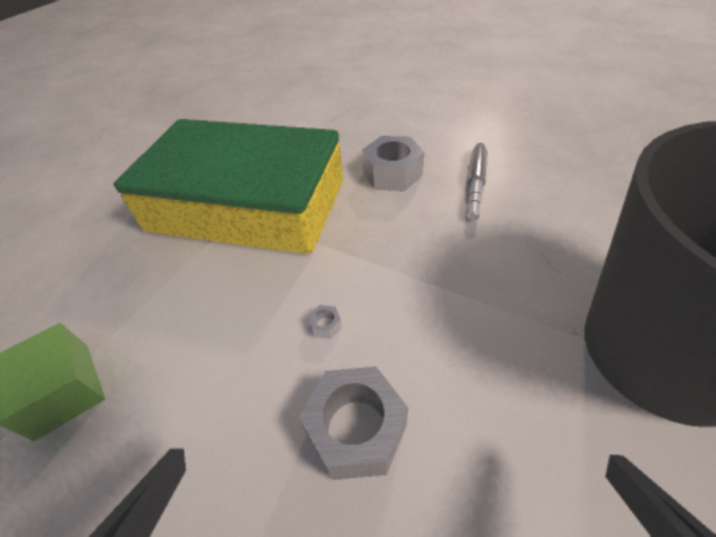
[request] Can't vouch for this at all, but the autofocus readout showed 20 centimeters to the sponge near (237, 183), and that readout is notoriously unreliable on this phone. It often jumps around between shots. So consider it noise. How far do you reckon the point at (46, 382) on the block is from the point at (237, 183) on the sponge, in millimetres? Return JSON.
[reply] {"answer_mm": 110}
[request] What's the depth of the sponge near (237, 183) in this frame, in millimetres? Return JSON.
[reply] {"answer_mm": 190}
